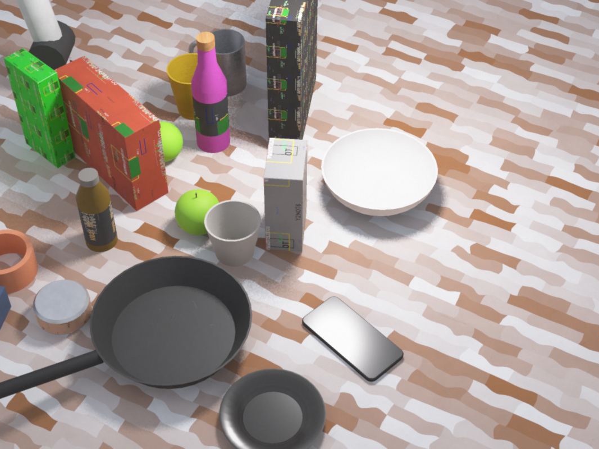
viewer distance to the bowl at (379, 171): 1.78 m
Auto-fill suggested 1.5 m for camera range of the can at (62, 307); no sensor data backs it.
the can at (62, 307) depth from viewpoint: 1.54 m
